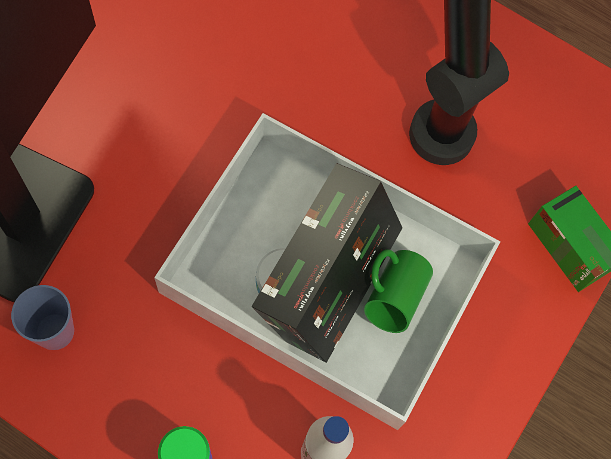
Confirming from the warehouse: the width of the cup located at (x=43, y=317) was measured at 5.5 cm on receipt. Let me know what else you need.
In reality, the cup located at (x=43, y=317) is 5.5 cm wide.
